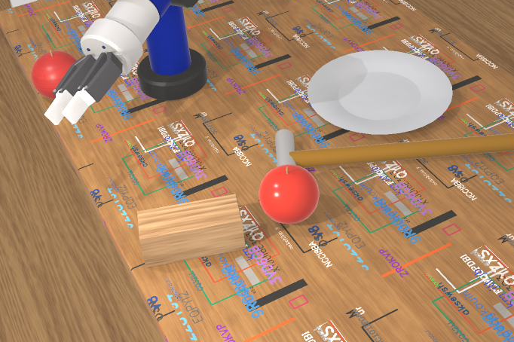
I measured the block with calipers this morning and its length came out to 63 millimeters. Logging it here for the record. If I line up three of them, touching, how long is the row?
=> 189 millimeters.
